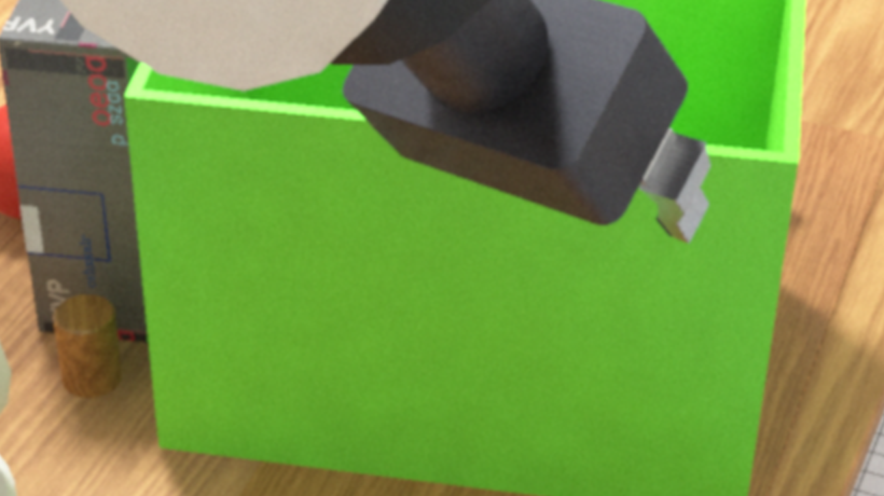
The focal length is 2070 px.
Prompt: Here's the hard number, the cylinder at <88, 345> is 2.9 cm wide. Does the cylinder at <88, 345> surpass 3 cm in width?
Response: No

